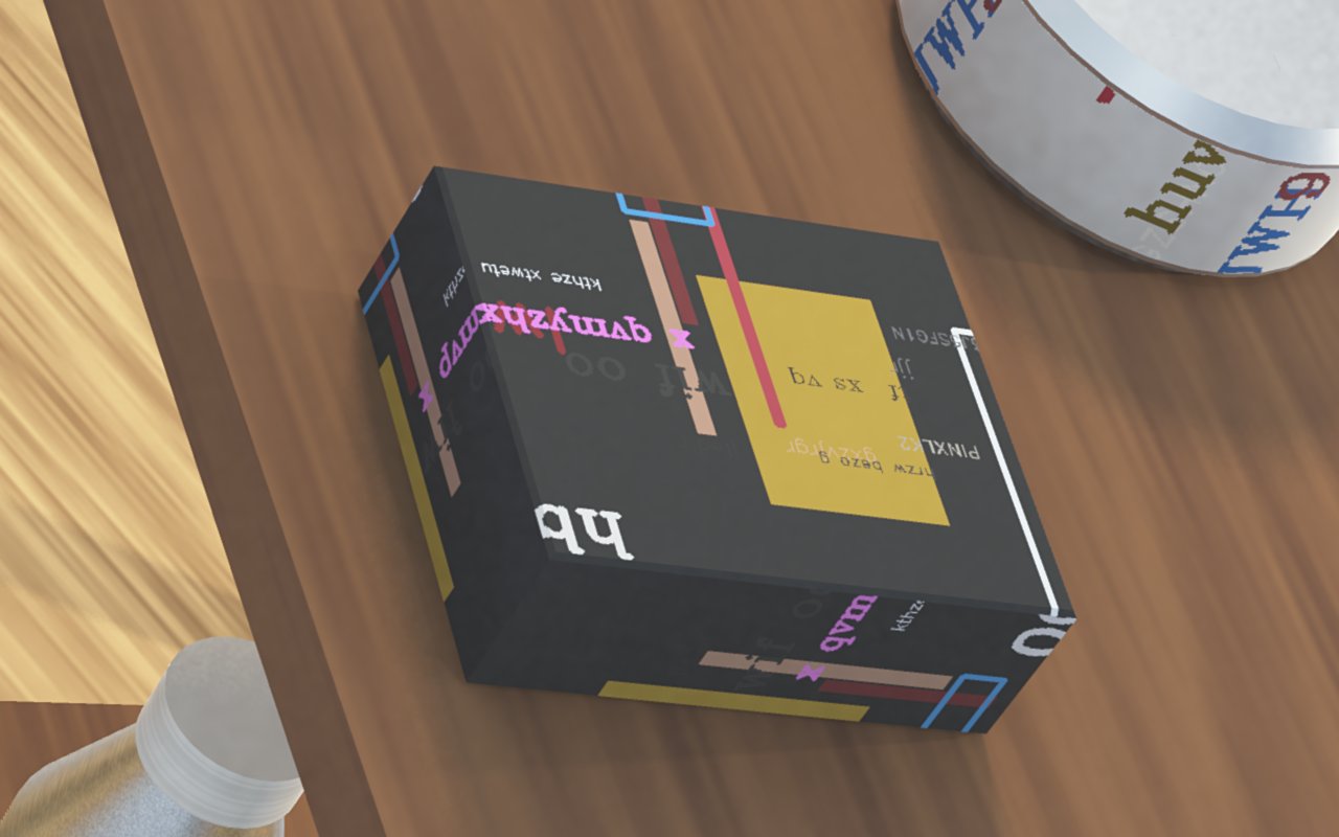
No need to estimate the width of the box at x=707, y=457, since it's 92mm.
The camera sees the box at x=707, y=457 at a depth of 755mm.
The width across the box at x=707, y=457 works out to 92mm.
